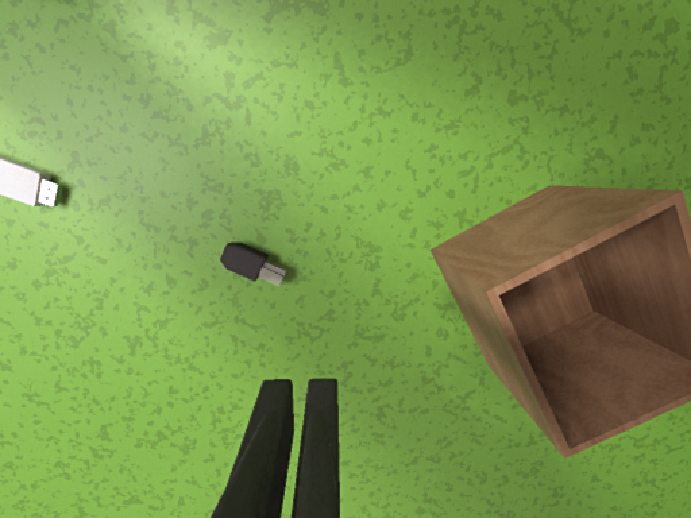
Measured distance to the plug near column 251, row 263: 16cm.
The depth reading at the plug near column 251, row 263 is 16cm.
